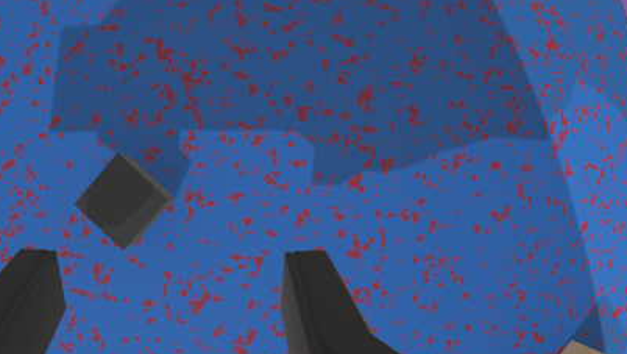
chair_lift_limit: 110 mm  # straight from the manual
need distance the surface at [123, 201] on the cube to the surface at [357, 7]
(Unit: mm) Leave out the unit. 92
